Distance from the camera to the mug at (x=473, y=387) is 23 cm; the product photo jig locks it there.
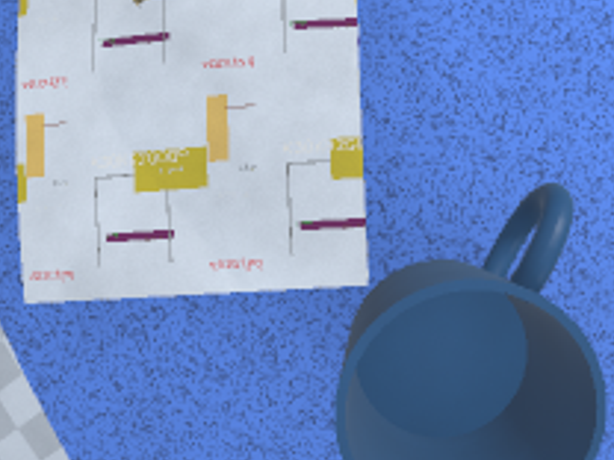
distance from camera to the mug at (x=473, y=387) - 23 cm.
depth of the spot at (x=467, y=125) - 23 cm.
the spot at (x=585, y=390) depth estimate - 16 cm.
